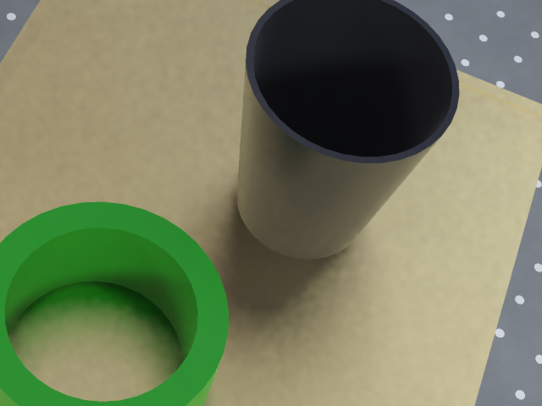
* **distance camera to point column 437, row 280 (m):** 0.58
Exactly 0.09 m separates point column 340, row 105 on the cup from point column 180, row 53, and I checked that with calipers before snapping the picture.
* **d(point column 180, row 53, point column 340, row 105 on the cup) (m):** 0.09
